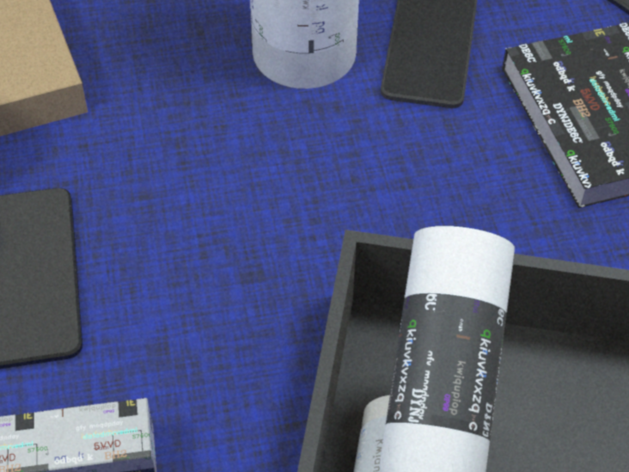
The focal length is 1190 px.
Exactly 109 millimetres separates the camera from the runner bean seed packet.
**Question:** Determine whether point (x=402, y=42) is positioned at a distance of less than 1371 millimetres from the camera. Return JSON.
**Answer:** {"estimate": true}

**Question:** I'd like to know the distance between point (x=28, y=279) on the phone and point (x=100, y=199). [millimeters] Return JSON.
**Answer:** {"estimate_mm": 92}

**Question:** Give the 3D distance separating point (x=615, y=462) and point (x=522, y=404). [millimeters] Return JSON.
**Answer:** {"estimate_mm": 72}

